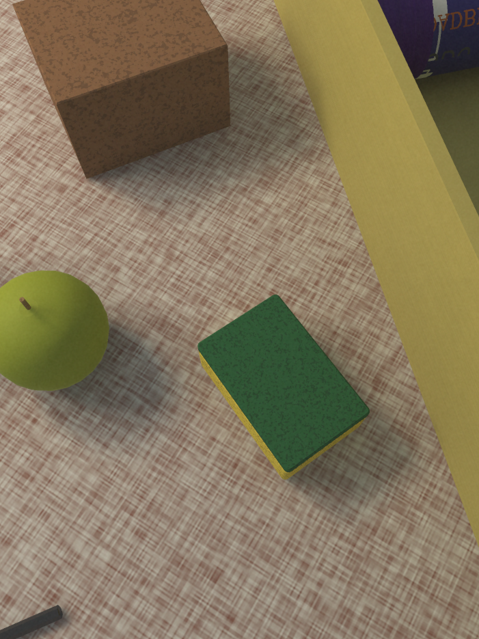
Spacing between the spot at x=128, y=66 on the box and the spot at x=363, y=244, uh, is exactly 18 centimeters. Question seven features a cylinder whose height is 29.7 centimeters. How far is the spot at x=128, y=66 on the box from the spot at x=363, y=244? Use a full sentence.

Between the spot at x=128, y=66 on the box and the spot at x=363, y=244, the distance is 18 centimeters.

